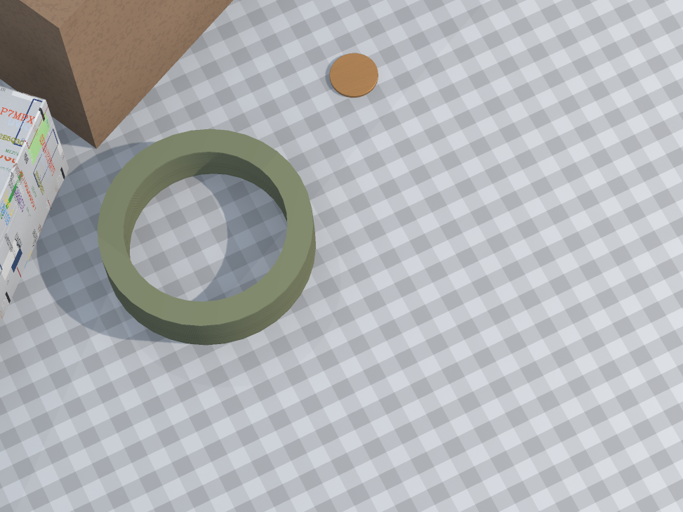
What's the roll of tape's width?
Approximately 9.9 centimeters
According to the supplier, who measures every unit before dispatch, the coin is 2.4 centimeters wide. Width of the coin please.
2.4 centimeters
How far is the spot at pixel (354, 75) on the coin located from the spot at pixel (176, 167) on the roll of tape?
Approximately 10.2 centimeters
